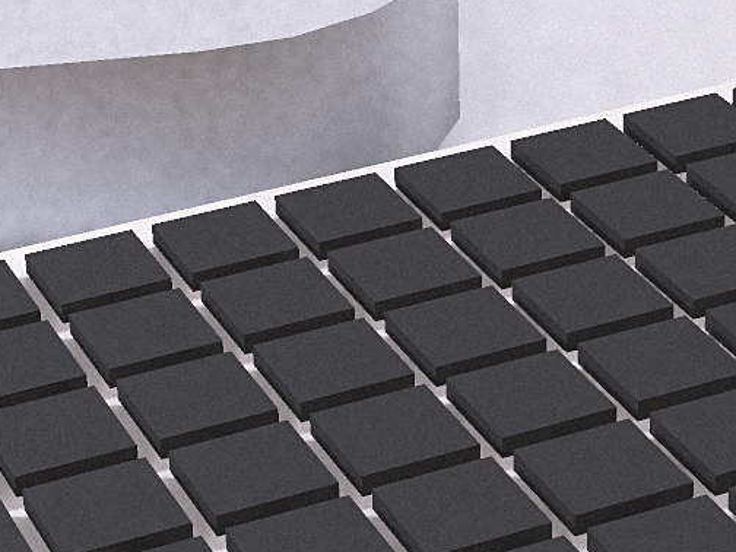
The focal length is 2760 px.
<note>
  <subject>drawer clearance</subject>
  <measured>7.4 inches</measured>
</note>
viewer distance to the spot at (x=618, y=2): 19.6 inches
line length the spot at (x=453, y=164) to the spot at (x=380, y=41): 1.2 inches
